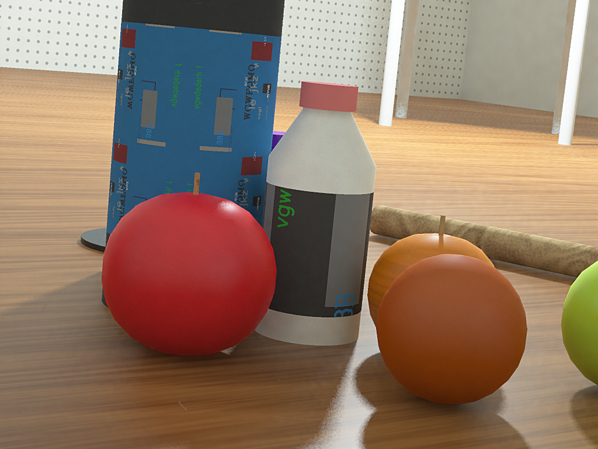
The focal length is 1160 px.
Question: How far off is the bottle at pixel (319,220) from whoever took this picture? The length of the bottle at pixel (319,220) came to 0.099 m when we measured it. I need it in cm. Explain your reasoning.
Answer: Actual size = 9.9 cm (as stated)
Endpoints: (304, 343), (330, 83)
Apparent size = sqrt((330 - 304)**2 + (343 - 83)**2) = 261 px
Distance = focal length * actual size / apparent size = 1160 * 9.9 / 261 = 44.0 cm
